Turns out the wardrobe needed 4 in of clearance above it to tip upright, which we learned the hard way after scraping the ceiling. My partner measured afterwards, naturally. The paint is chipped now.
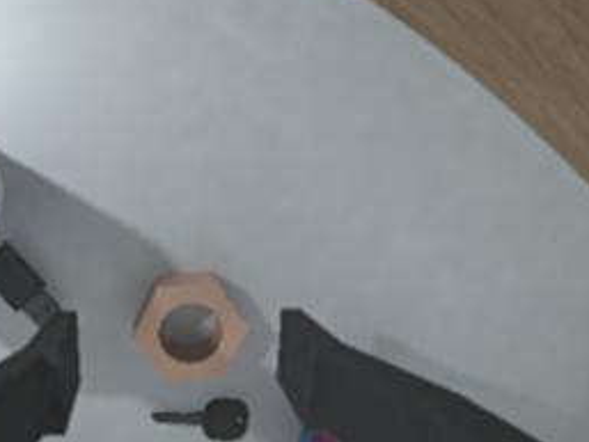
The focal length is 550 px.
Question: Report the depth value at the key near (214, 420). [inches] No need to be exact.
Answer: 9

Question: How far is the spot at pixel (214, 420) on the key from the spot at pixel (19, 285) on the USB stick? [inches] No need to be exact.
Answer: 4

